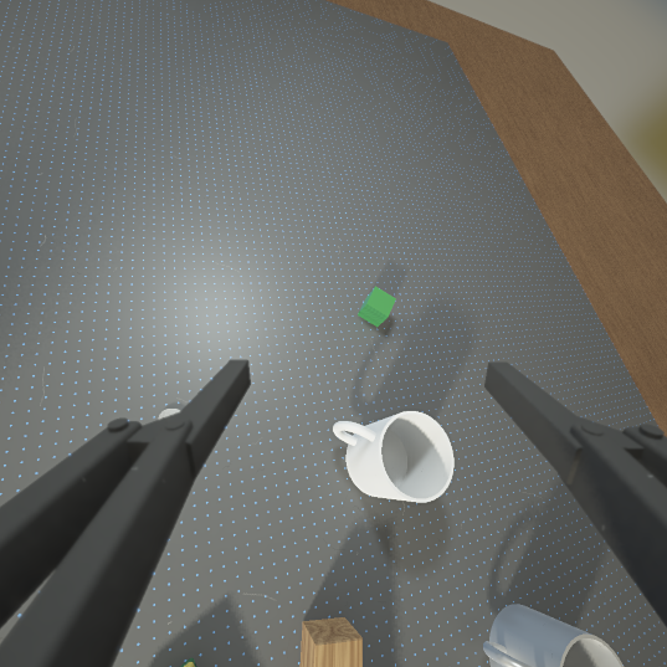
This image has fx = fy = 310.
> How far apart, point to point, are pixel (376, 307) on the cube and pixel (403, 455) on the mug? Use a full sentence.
The 3D distance between pixel (376, 307) on the cube and pixel (403, 455) on the mug comes to 19.8 cm.
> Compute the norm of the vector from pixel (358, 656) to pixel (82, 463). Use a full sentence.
The direct distance between pixel (358, 656) and pixel (82, 463) works out to 32.6 cm.
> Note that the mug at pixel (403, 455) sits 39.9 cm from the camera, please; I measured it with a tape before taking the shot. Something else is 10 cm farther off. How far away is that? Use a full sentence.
That would be 49.9 cm.
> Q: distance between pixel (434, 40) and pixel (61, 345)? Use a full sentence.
A string stretched from pixel (434, 40) to pixel (61, 345) would measure 126.8 cm.
